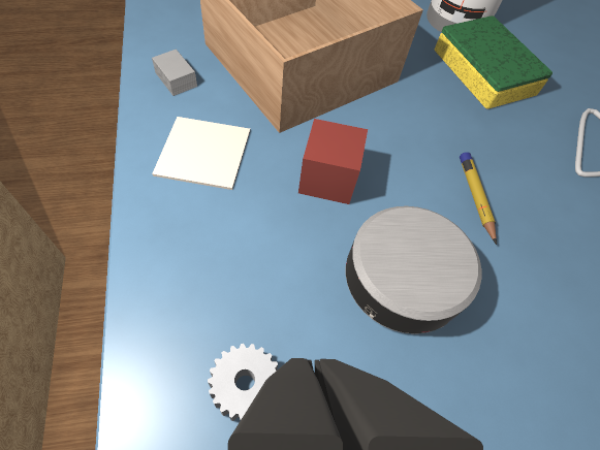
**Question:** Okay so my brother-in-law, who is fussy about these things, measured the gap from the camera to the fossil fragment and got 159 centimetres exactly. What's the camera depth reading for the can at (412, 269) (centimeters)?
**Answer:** 27.2 cm

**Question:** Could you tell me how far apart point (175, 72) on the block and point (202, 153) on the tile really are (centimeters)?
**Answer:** 8.9 cm

